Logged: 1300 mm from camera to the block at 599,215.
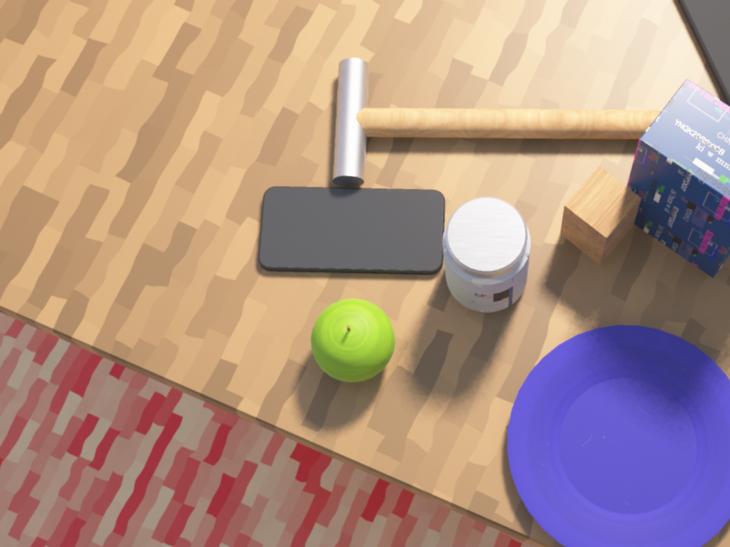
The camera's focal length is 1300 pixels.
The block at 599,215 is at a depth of 1300 mm.
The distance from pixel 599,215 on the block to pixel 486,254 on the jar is 134 mm.
